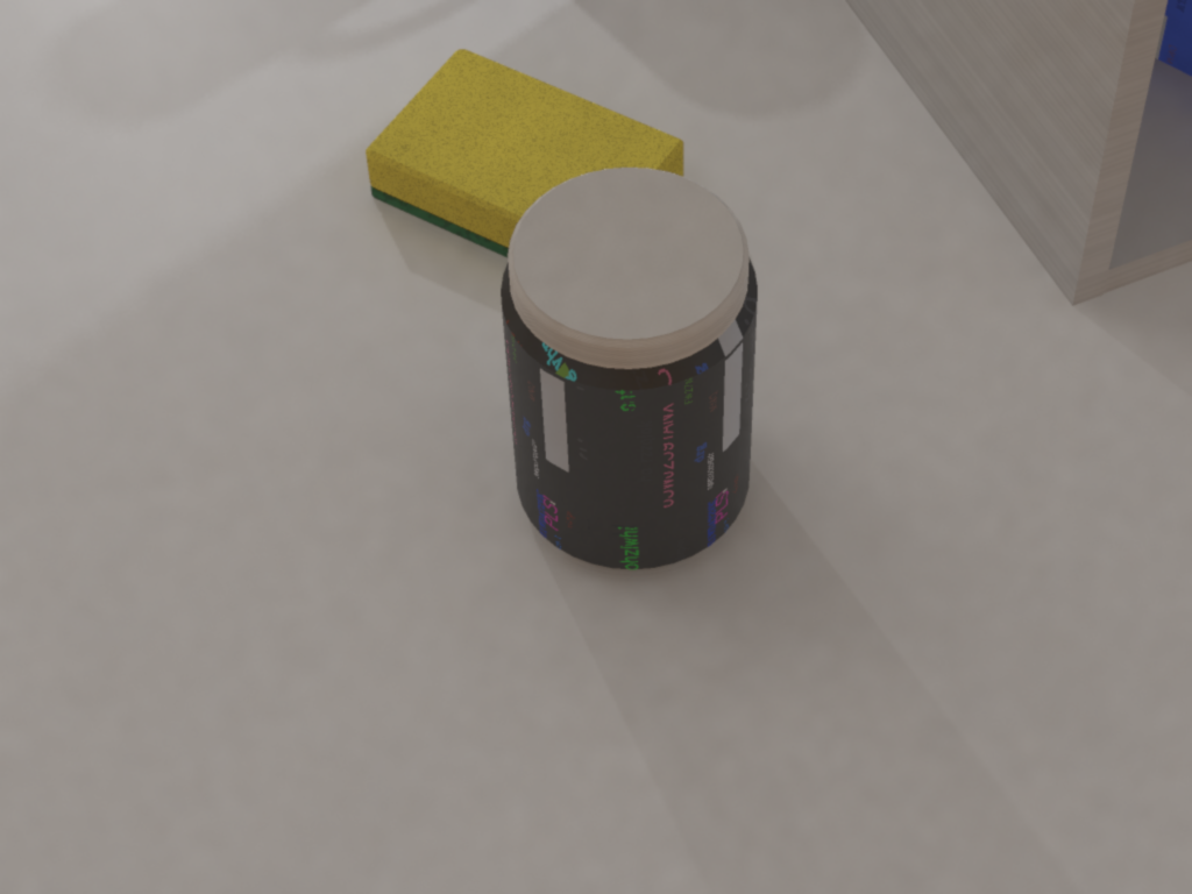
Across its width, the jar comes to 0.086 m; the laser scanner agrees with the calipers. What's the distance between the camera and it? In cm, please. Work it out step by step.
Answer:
True span = 8.6 cm (as stated)
Opposite edges: (506, 368), (753, 368)
Apparent span = 753 - 506 = 247 px
Focal length ~ 2410 px
Depth = focal length * true span / apparent span = 2410 * 8.6 / 247 = 83.9 cm
